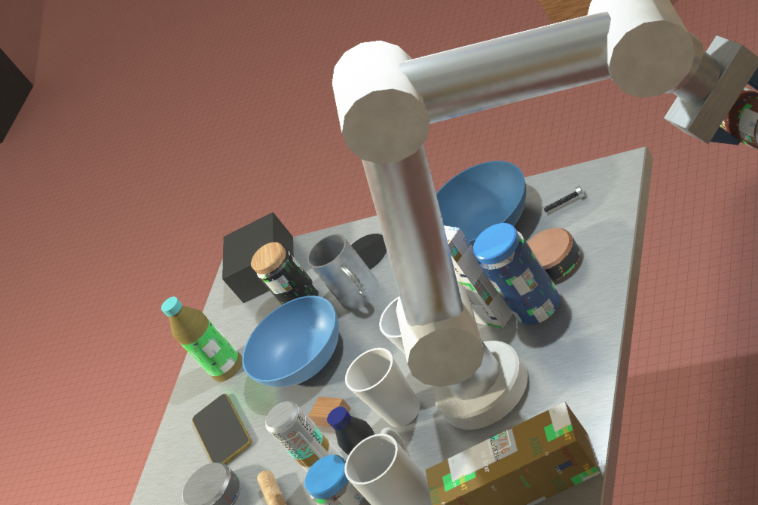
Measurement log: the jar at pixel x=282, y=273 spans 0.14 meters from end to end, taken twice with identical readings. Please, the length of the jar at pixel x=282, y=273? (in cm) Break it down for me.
Physical size = 14.0 cm (given)
So the length is 14.0 cm.
